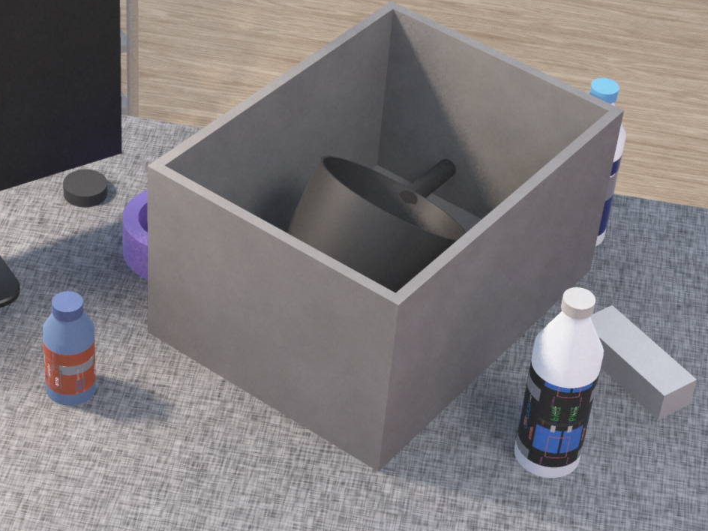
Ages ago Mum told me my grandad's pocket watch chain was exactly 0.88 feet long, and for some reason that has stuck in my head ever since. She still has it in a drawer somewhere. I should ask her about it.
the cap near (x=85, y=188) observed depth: 6.7 feet
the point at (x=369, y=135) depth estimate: 6.9 feet
